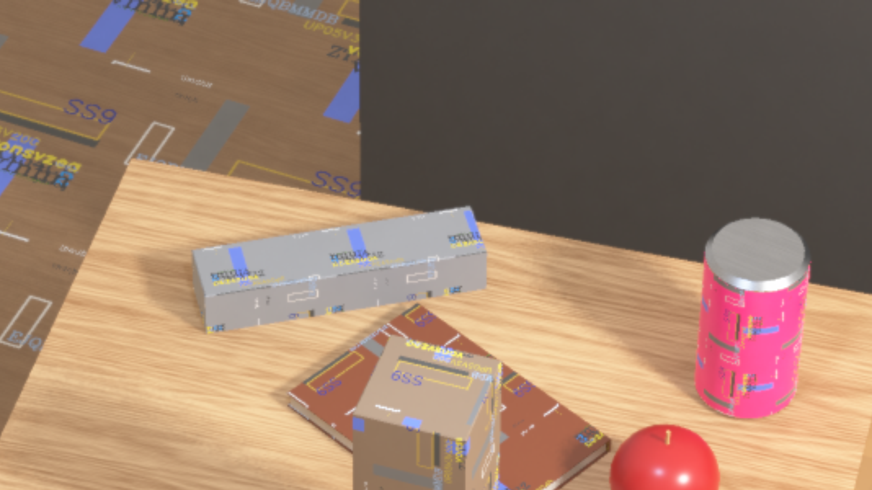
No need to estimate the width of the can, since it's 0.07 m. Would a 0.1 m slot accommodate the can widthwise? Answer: Yes.
